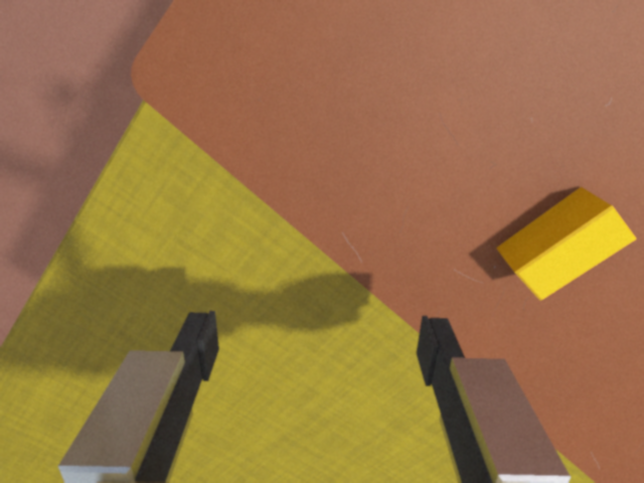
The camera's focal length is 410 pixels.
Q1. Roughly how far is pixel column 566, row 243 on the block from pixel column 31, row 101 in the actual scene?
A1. 122.6 centimetres or so.

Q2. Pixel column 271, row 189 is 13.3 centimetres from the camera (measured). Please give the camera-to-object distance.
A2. 13.3 centimetres, as you mentioned.

